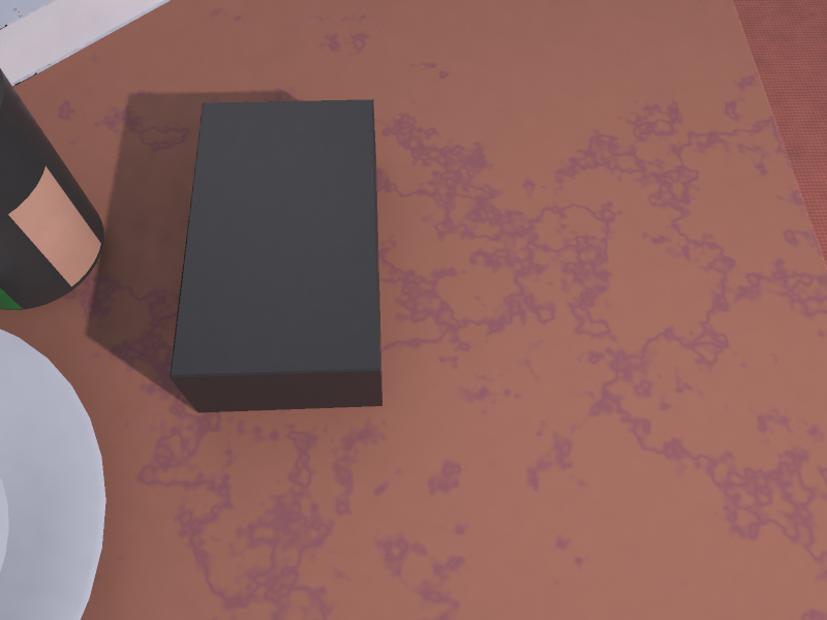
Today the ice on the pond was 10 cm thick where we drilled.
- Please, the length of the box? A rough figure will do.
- Approximately 15 cm
